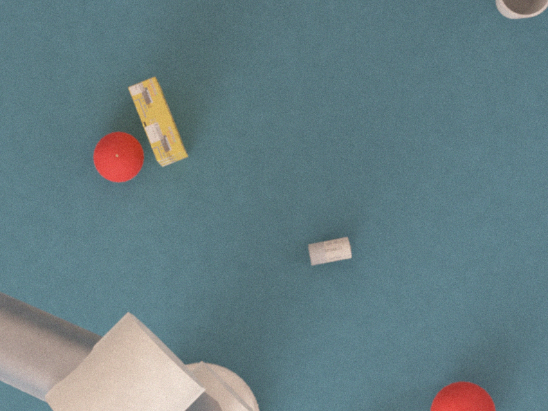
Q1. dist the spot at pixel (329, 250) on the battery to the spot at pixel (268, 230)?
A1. about 0.08 meters

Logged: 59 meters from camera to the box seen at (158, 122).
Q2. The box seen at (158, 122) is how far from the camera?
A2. 59 meters can't be right. It looks like about 2.55 meters.

